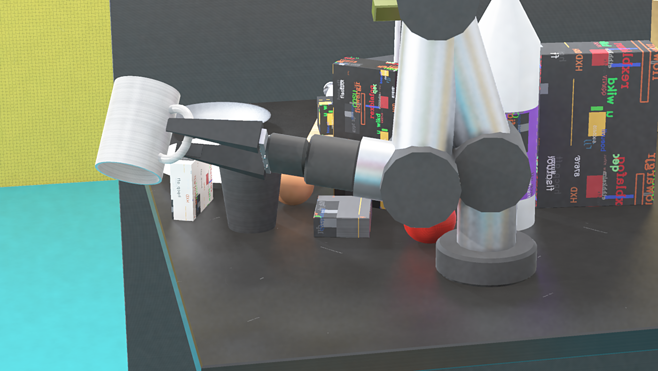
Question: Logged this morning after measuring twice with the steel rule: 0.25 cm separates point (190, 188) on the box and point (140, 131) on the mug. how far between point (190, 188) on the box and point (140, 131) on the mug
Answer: I think there's been a mix-up: it looks like 0.25 metres, not 0.25 cm.

